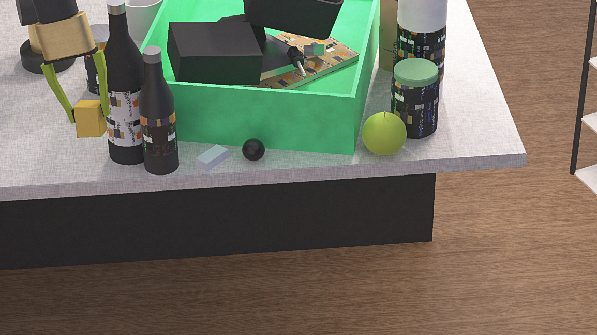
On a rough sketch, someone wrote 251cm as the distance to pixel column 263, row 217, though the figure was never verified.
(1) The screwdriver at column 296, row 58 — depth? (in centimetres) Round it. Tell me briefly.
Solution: About 248cm from the camera.
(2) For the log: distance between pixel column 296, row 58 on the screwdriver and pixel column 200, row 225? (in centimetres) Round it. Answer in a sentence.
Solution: I'd say 105cm.
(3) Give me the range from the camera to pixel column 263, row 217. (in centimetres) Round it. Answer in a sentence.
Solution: That's 345cm.
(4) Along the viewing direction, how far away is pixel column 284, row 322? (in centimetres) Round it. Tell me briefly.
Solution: Roughly 330cm from the viewpoint.
